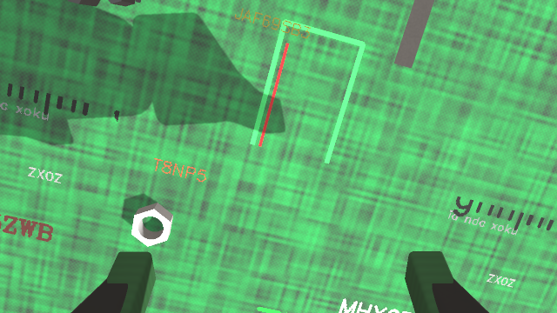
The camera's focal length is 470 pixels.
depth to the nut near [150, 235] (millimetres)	173
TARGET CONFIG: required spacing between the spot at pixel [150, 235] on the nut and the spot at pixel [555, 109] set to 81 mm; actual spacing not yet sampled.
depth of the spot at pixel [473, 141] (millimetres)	174
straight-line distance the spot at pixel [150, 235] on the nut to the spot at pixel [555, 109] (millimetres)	156
